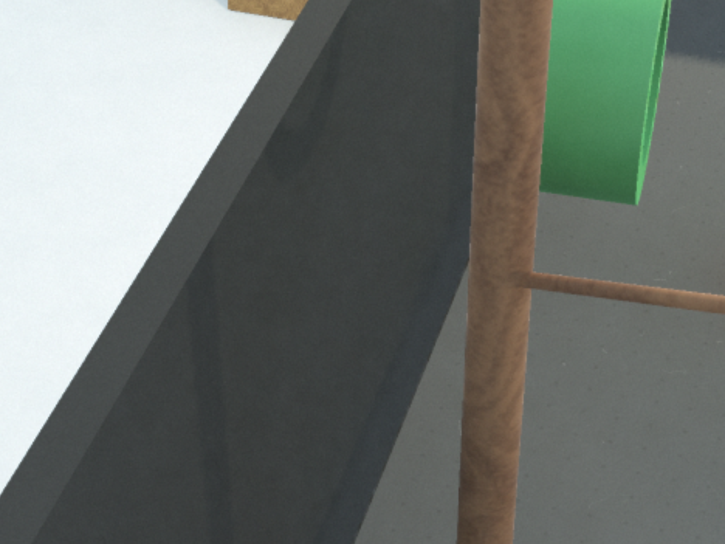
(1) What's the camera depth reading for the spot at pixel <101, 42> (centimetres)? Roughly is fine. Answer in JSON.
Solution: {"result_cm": 314}
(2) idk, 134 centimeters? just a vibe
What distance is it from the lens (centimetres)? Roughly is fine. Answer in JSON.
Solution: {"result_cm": 314}
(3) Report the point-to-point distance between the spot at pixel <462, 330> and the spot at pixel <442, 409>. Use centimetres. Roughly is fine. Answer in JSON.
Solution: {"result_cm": 7}
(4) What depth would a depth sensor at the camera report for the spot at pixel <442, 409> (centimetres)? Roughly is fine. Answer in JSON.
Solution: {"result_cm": 110}
